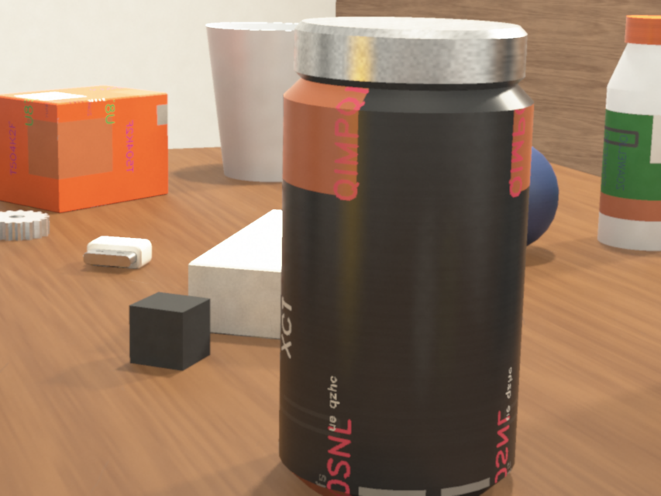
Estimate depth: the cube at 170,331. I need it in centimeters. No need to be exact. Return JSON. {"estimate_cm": 48}
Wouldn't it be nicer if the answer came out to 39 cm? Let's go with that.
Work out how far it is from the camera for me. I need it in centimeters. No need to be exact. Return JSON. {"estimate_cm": 48}
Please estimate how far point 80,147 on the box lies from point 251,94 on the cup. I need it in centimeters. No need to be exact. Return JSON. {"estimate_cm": 13}
